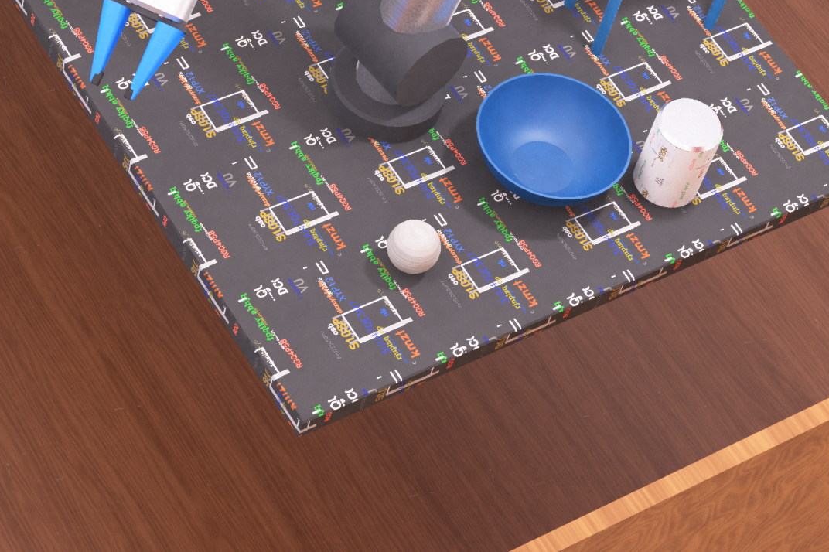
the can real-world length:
0.13 meters
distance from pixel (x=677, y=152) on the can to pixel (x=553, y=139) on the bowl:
0.16 meters
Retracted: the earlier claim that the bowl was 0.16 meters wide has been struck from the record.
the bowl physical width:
0.17 meters
